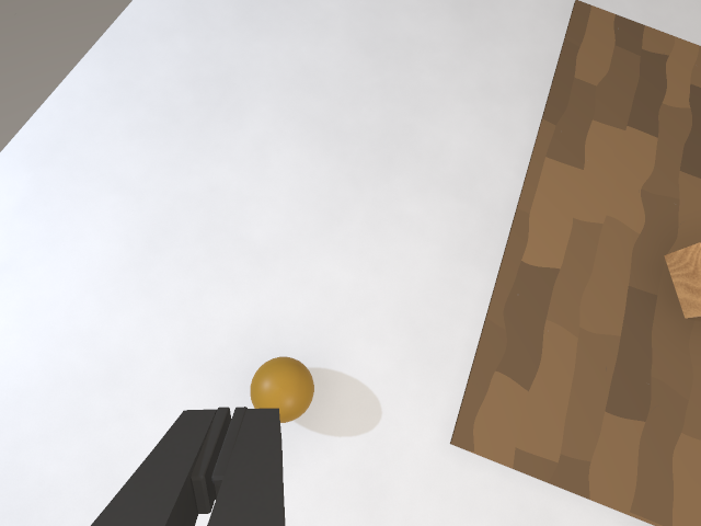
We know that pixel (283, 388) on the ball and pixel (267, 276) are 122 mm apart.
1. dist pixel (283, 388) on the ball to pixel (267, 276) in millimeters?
That's given as 122 mm.
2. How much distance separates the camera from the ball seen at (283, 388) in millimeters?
The depth is 339 mm.
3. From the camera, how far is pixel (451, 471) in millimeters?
383 mm from the camera.
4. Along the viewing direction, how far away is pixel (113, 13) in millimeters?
Depth: 1884 mm.
